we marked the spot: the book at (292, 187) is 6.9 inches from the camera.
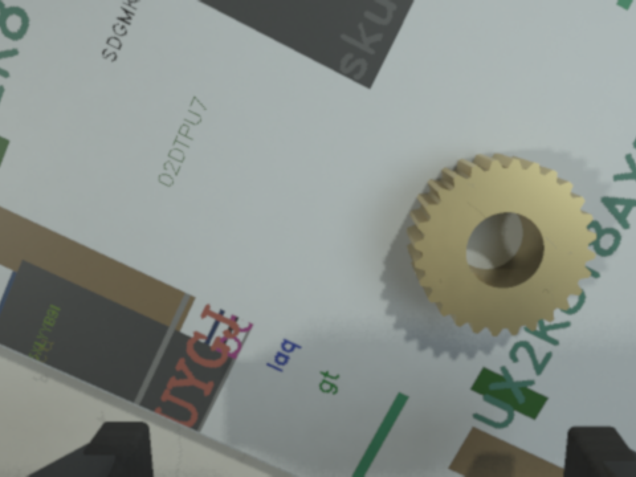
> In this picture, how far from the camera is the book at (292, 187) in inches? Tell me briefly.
The book at (292, 187) sits 6.9 inches from the camera.
